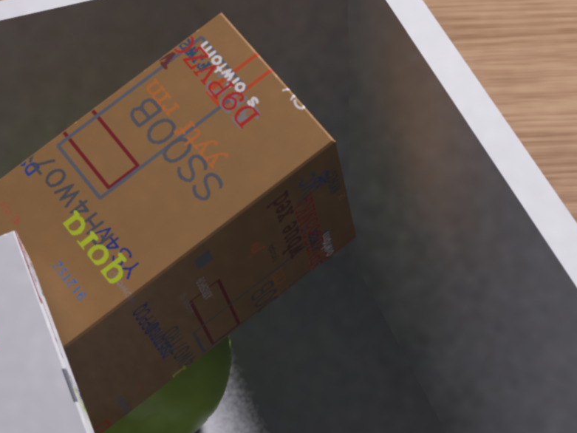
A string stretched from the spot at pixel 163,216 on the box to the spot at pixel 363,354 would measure 203 mm.
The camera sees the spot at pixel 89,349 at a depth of 583 mm.
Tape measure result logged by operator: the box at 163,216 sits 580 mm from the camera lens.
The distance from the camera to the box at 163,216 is 580 mm.
